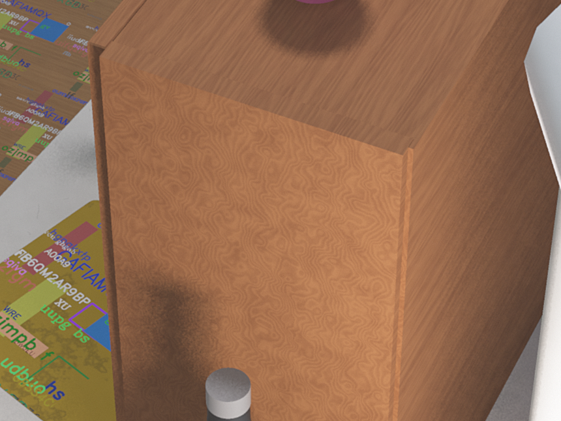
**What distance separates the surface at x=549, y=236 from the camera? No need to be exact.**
6 ft, roughly.

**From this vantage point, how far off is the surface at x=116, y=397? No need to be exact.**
6 ft, roughly.

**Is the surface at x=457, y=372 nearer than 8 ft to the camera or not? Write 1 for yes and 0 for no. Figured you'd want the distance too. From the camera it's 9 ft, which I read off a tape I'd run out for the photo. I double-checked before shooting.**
0

